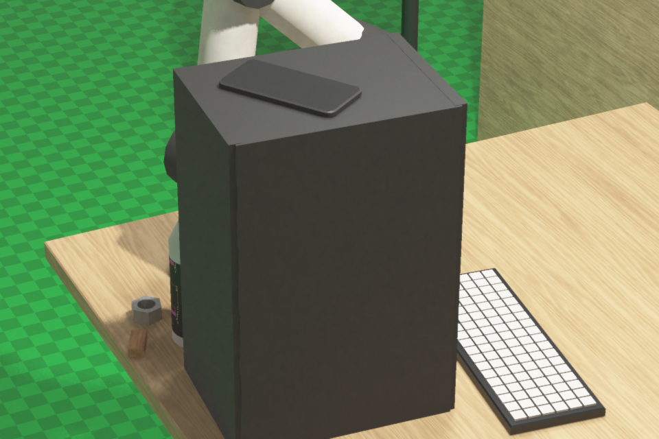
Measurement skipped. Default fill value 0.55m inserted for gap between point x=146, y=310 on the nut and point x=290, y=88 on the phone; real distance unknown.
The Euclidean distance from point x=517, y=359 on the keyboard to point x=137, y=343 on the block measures 0.5m.
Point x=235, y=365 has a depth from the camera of 2.44m.
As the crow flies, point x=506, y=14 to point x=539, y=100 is 0.2m.
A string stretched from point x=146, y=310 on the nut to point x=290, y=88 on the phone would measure 0.5m.
